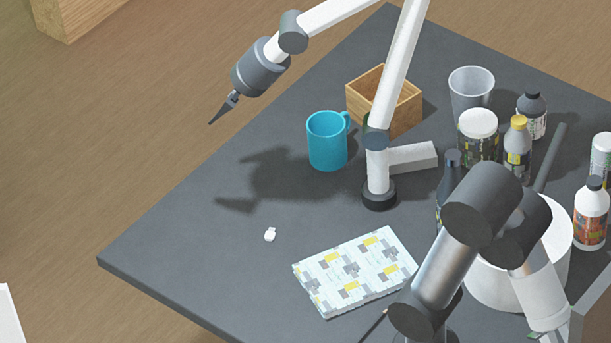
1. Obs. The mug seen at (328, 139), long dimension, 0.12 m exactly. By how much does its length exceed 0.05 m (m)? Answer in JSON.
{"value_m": 0.07}
